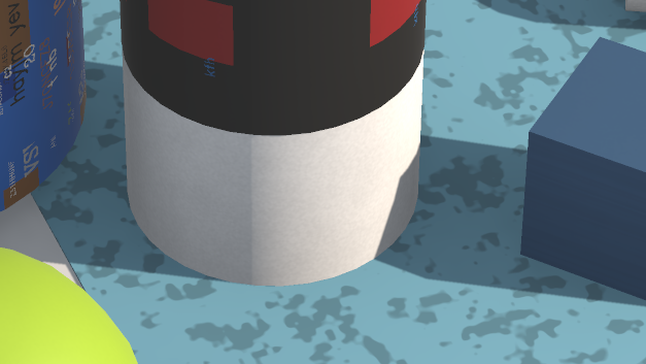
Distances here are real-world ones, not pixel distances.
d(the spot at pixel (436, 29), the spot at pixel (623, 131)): 8.5 cm
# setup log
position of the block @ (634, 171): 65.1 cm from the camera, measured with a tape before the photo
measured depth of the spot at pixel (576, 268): 67.5 cm
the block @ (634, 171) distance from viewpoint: 65.1 cm
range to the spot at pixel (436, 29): 73.3 cm
